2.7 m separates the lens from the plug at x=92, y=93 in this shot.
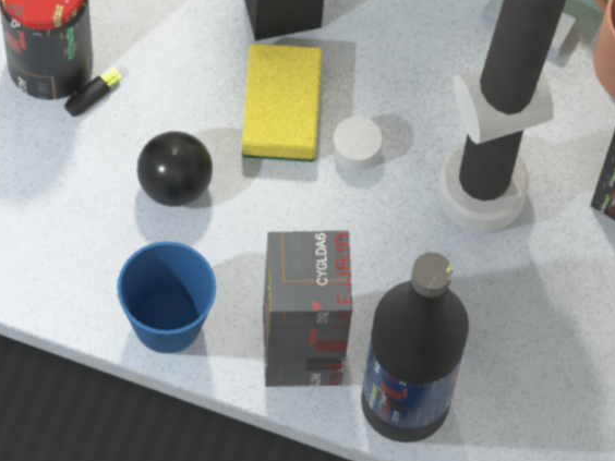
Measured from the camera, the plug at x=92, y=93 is 2.7 m away.
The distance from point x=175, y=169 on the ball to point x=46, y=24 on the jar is 0.2 m.
